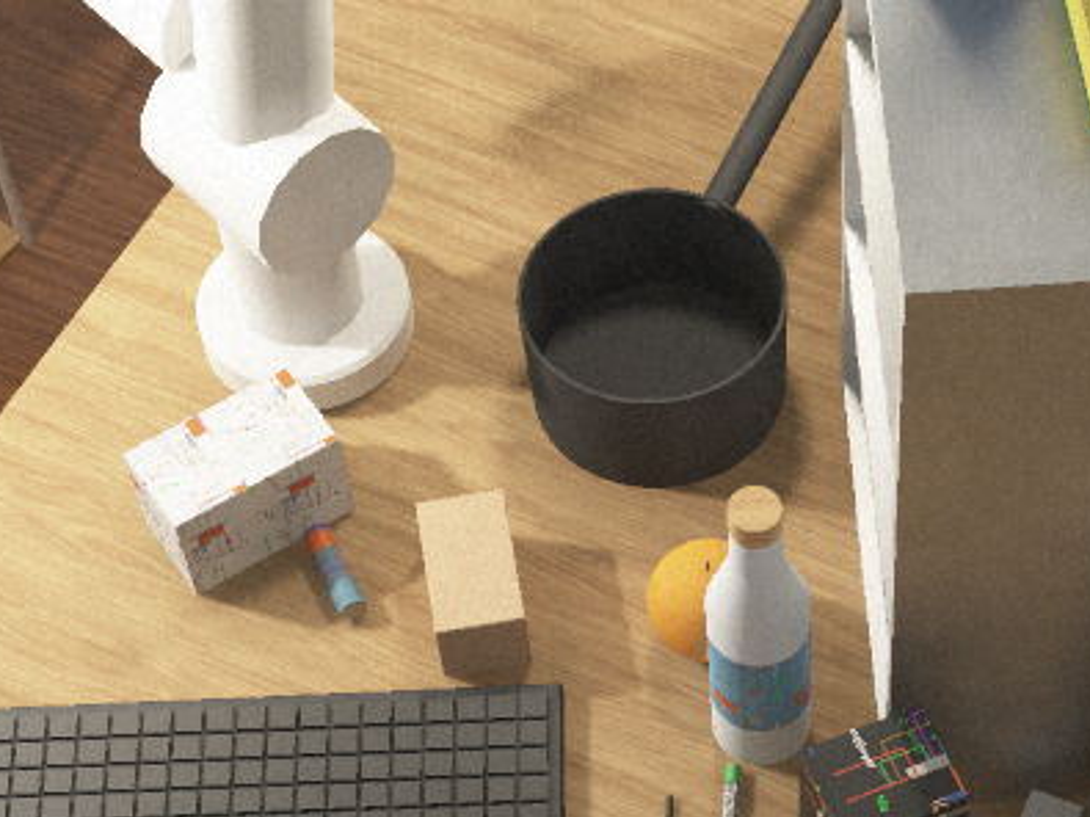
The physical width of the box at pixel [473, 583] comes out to 0.06 metres.
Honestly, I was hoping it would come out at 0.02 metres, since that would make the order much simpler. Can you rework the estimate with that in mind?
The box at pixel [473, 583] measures 0.06 metres across.
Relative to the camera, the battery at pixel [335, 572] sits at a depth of 1.92 metres.
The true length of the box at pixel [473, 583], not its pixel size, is 0.11 metres.
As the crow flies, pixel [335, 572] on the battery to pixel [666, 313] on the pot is 0.29 metres.
